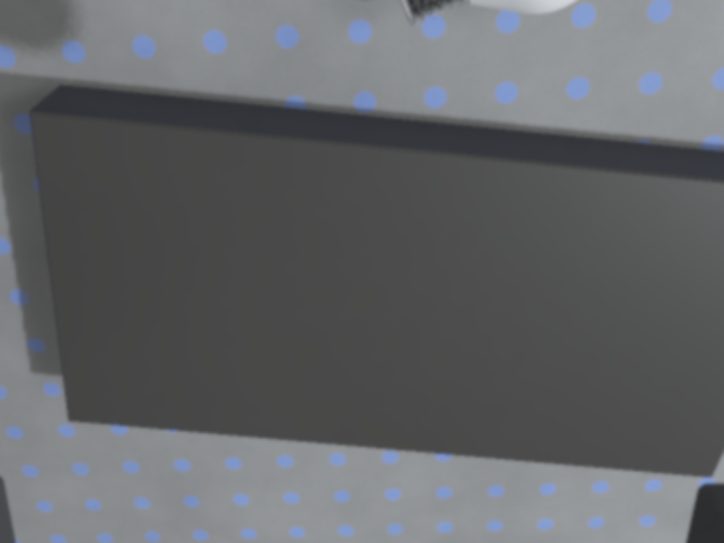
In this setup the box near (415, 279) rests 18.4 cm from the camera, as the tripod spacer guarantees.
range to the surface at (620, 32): 17.1 cm.
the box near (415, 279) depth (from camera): 18.4 cm.
